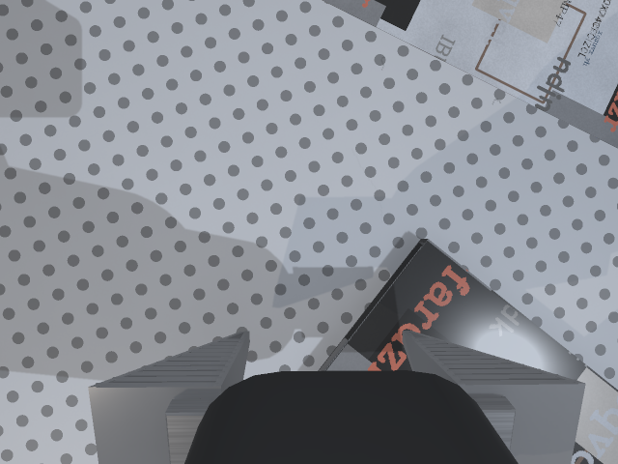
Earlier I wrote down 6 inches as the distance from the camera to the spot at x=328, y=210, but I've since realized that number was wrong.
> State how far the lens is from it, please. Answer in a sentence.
The camera is separated from the spot at x=328, y=210 by 6.6 inches.
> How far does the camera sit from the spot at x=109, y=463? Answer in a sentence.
The camera sees the spot at x=109, y=463 at a depth of 4 inches.
